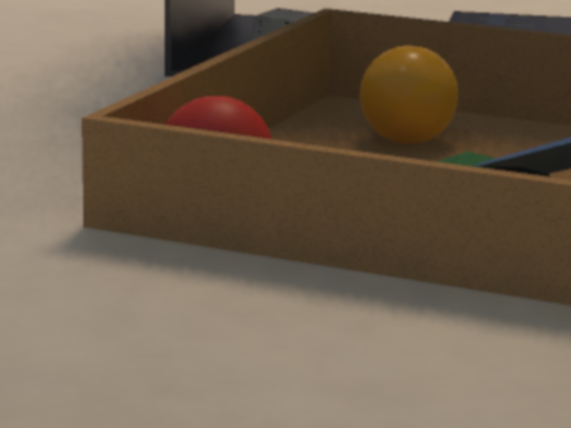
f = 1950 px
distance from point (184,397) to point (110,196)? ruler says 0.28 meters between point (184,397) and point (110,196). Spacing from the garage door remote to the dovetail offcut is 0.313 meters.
0.28 meters
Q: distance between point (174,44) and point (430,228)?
around 0.56 meters
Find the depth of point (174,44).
around 1.688 meters
